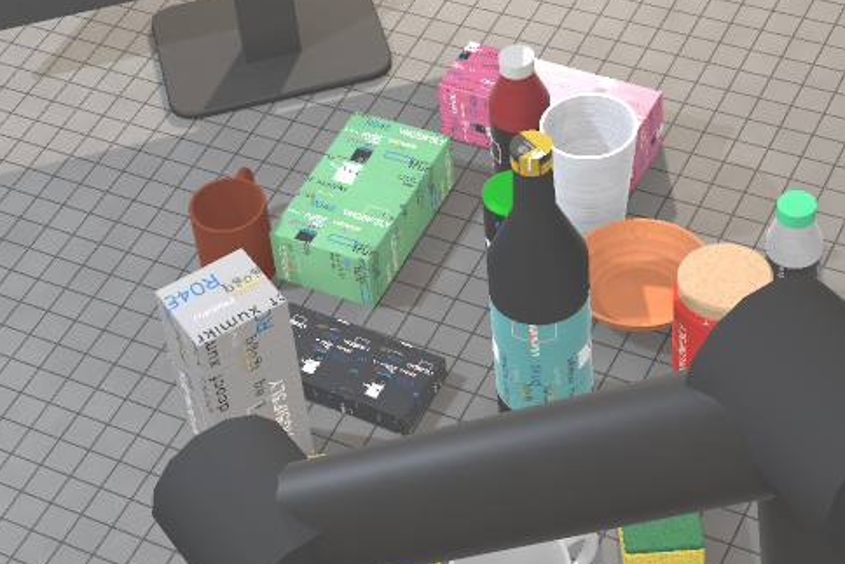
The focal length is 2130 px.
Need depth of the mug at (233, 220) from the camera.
Approximately 1.9 m.
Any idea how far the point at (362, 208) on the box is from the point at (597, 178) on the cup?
Approximately 0.2 m.
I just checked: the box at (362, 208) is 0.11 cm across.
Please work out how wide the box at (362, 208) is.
That 0.11 cm doesn't fit this picture. I'd estimate 0.11 m.
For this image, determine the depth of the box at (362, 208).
Approximately 1.84 m.
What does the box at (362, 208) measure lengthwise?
Approximately 0.18 m.
